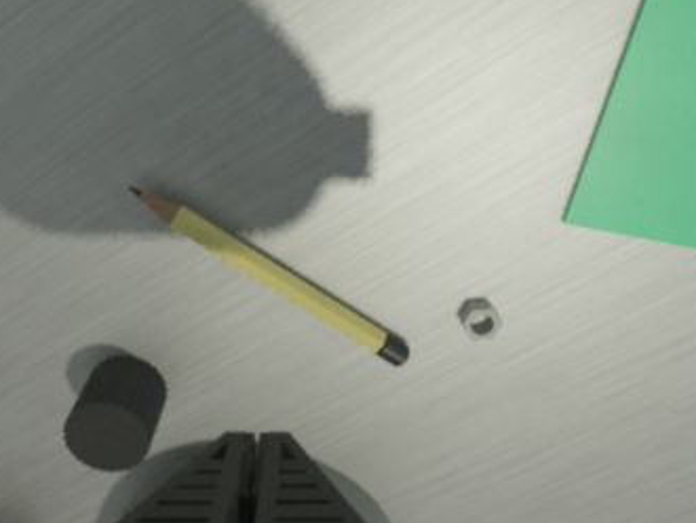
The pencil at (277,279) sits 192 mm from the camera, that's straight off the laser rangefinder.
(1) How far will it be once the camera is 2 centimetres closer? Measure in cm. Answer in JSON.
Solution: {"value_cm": 17.2}
